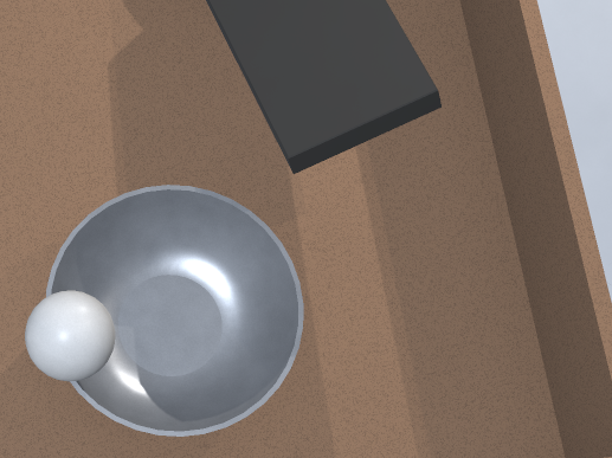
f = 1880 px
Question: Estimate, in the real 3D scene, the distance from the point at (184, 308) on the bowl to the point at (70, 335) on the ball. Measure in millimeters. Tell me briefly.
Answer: Around 122 mm.

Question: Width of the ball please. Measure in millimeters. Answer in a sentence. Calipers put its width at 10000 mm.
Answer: That 10000 mm doesn't fit this picture. I'd estimate 50 mm.

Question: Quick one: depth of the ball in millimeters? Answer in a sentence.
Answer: That's 1053 mm.

